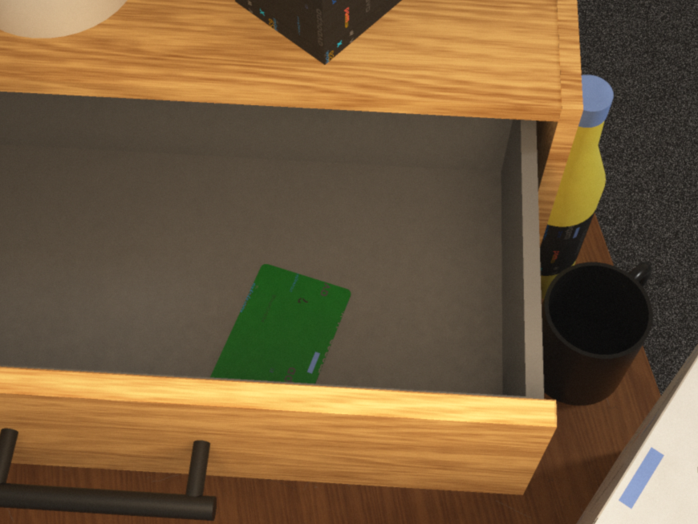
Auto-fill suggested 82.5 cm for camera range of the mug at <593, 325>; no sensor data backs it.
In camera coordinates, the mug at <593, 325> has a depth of 80.9 cm.
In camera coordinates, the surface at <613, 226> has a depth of 163.2 cm.
